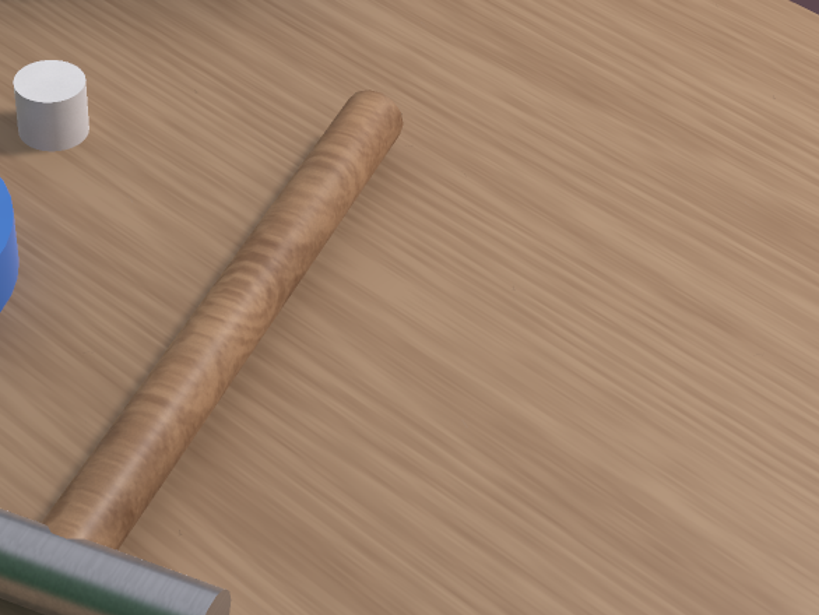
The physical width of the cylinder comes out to 2.8 cm.
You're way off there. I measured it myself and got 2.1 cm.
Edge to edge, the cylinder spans 2.1 cm.
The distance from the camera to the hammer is 48.3 cm.
